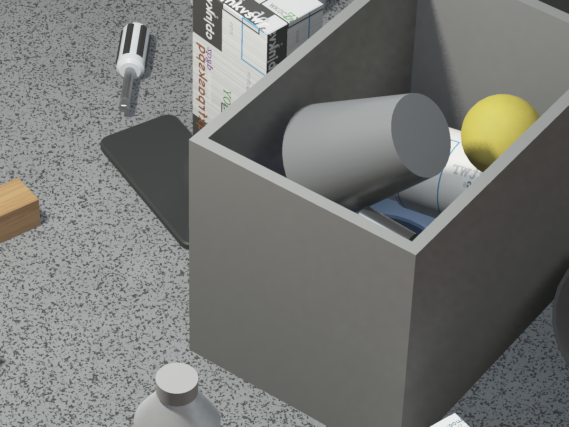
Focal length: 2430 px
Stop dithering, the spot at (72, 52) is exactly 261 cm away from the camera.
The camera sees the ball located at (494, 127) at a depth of 221 cm.
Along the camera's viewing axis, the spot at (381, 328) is 209 cm out.
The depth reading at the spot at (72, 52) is 261 cm.
